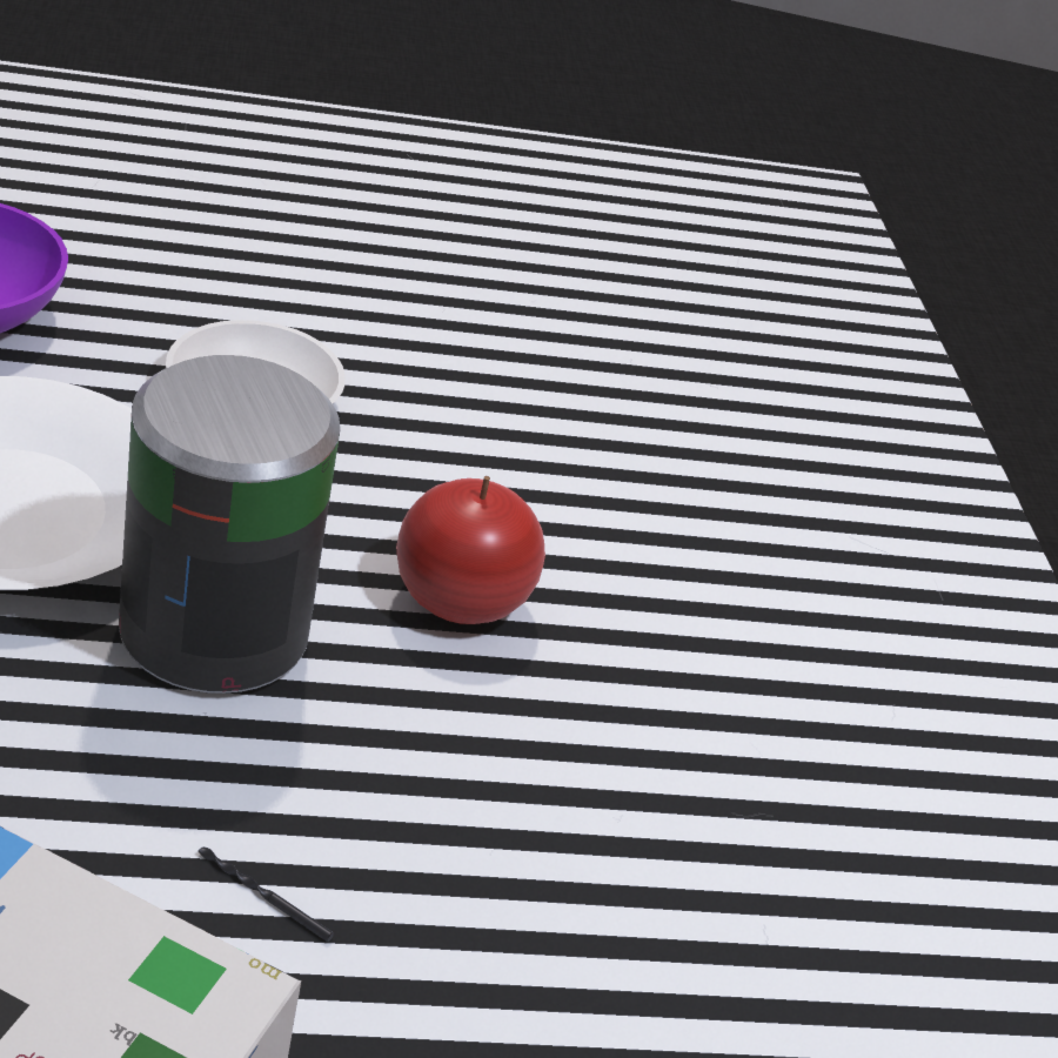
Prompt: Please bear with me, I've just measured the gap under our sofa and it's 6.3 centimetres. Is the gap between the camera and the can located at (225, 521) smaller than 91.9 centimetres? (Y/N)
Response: Y

